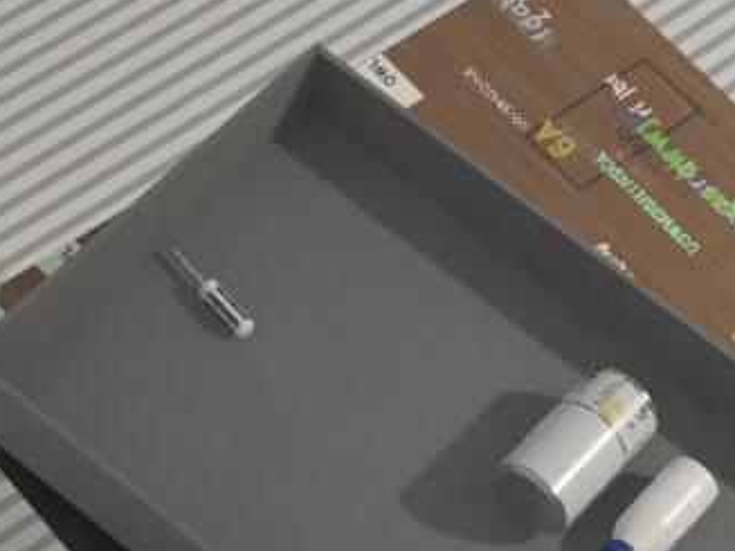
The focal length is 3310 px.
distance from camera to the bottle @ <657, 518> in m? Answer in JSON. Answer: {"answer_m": 2.4}
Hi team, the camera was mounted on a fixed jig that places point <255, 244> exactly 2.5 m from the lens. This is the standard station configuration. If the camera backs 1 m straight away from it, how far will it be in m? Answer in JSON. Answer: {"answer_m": 3.5}
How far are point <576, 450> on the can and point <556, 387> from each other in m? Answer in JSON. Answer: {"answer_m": 0.11}
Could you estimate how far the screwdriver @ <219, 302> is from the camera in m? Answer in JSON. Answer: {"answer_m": 2.45}
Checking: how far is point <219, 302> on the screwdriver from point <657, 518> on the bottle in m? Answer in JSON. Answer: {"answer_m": 0.36}
